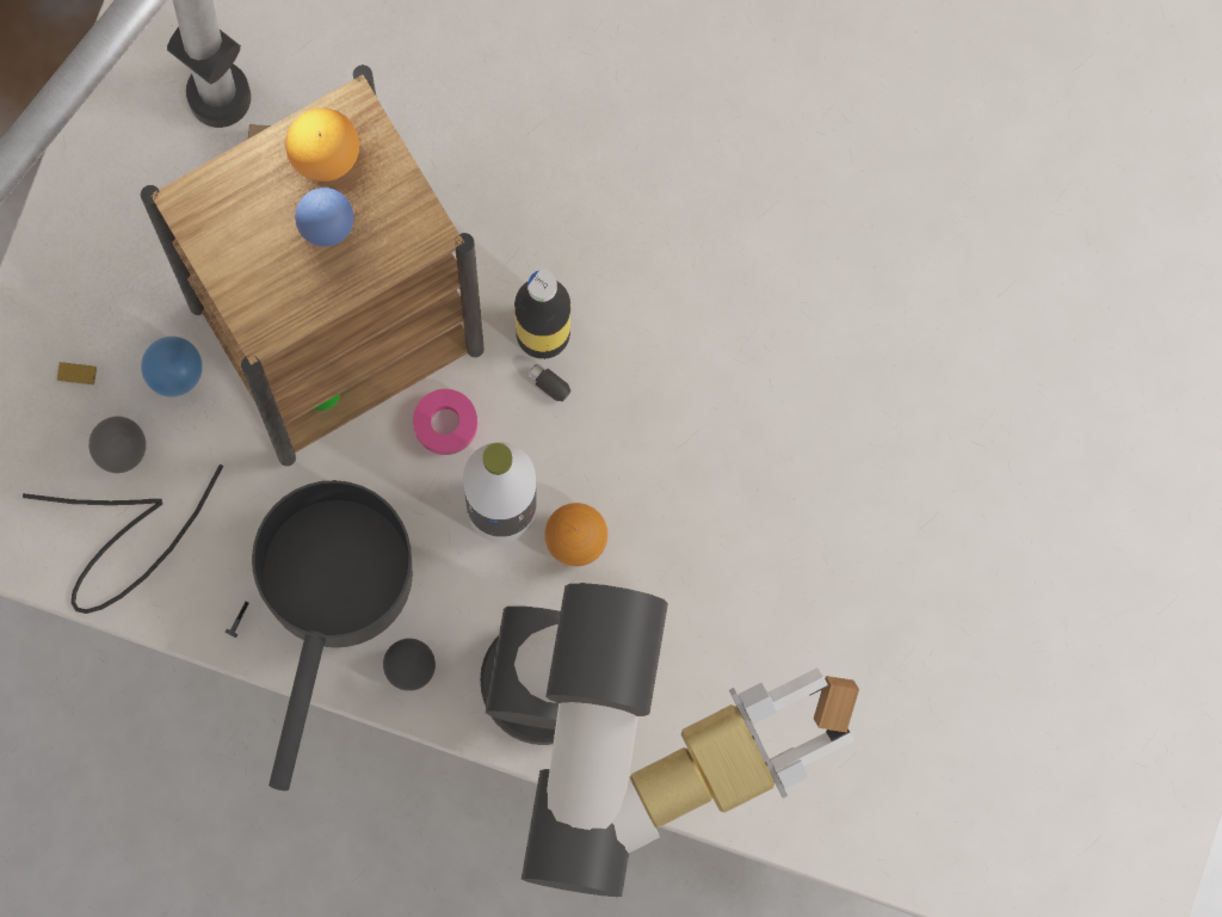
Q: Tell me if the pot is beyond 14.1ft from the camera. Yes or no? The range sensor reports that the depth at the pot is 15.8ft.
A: yes
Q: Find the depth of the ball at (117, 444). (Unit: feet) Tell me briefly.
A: Depth: 15.7ft.
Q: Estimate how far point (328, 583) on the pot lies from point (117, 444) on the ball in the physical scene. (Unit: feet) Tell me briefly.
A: 1.1ft
